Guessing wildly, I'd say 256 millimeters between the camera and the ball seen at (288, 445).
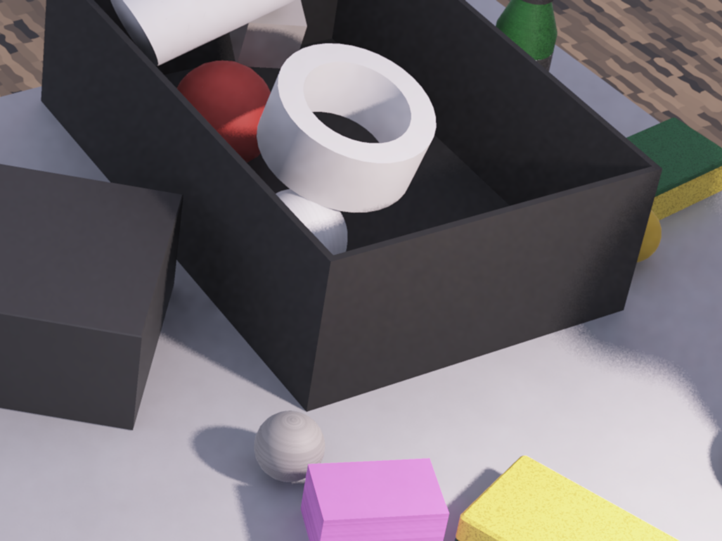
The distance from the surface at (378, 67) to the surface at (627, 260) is 214 millimeters.
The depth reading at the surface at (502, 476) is 1245 millimeters.
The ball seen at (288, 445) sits 1226 millimeters from the camera.
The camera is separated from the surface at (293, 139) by 1348 millimeters.
